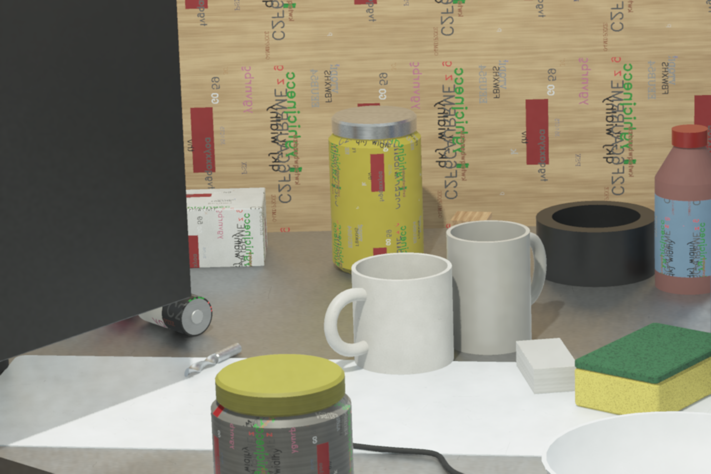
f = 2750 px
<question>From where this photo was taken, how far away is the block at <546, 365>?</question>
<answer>2.06 meters</answer>
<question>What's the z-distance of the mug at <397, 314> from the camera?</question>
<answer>2.1 meters</answer>
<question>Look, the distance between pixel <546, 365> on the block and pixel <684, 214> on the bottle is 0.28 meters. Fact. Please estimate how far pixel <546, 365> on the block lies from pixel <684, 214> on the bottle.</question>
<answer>0.28 meters</answer>
